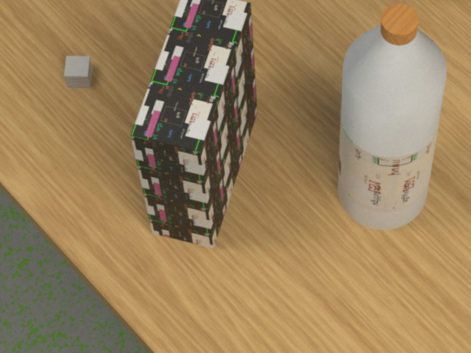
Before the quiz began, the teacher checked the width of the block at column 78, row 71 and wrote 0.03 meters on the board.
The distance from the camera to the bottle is 1.37 meters.
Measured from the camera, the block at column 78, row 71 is 1.64 meters away.
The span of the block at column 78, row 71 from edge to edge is 0.03 meters.
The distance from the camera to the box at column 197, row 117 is 1.39 meters.
